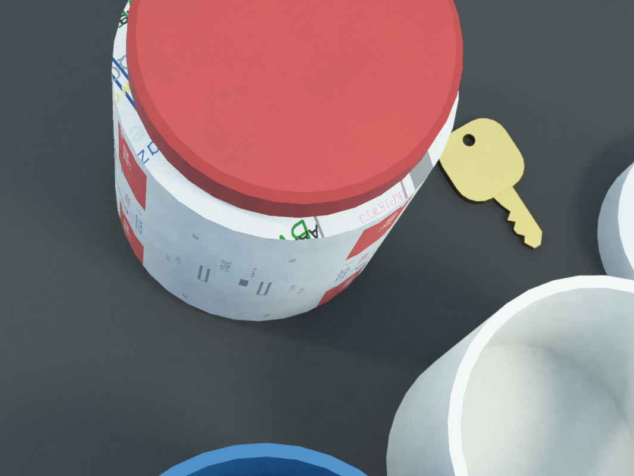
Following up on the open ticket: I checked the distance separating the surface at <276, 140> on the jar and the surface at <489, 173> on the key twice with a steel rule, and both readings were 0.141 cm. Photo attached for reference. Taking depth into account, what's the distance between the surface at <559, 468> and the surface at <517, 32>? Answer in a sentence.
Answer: My estimate is 0.136 meters.
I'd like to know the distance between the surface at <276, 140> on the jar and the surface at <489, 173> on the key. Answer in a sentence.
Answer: 0.141 cm can't be right. It looks like about 0.141 meters.
